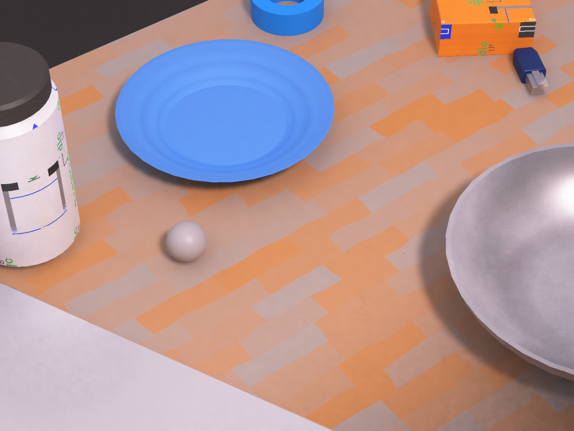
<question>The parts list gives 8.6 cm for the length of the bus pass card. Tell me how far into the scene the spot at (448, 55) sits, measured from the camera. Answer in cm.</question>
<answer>92</answer>
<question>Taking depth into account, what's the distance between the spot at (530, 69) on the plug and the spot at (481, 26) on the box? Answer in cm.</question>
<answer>4.7</answer>
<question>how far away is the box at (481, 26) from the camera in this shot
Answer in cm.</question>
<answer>90.3</answer>
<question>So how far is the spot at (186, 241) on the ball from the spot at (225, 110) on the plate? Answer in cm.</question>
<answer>14.3</answer>
